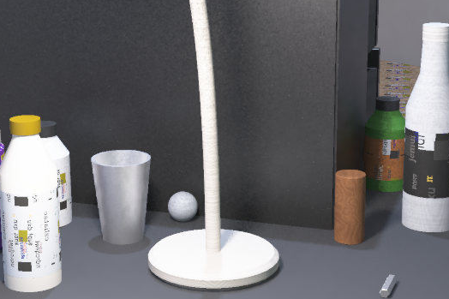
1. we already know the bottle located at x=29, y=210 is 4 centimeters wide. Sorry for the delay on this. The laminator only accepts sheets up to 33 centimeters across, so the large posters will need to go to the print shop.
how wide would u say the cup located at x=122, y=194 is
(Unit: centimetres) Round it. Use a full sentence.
The span of the cup located at x=122, y=194 from edge to edge is 4 centimeters.
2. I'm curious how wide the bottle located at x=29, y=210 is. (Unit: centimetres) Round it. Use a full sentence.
The width of the bottle located at x=29, y=210 is 4 centimeters.
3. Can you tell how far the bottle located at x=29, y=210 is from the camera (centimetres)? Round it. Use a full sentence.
The bottle located at x=29, y=210 has a depth from the camera of 71 centimeters.
